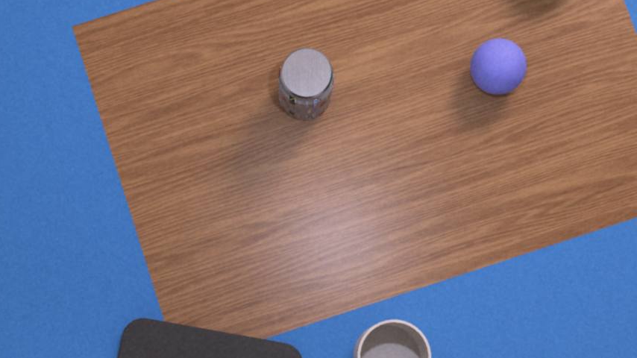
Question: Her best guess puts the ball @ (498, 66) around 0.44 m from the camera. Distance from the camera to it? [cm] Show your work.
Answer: Actual size ≈ 6.5 cm
Opposite edges: (473, 54), (523, 78)
Size in the image = √((523 − 473)² + (78 − 54)²) = 55 px
Focal length ≈ 1140 px
Distance = focal length × actual size ÷ size in the image = 1140 × 6.5 ÷ 55 = 134.7 cm
